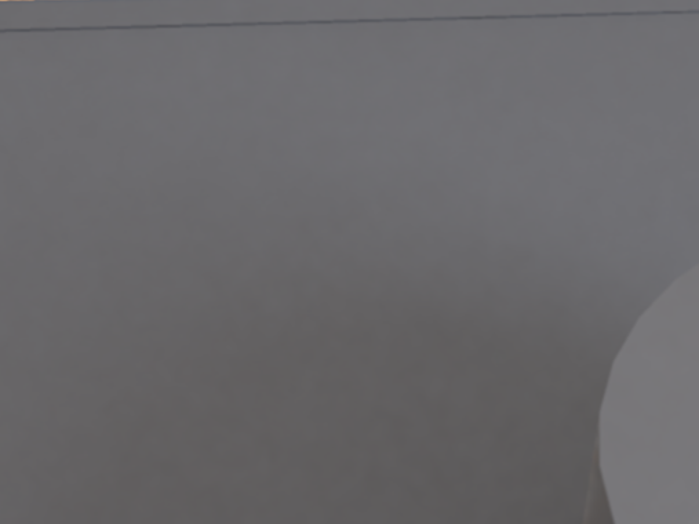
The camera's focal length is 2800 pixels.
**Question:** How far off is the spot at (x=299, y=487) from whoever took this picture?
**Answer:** Around 0.353 meters.

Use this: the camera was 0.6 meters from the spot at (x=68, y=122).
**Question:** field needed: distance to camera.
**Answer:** 0.6 meters.

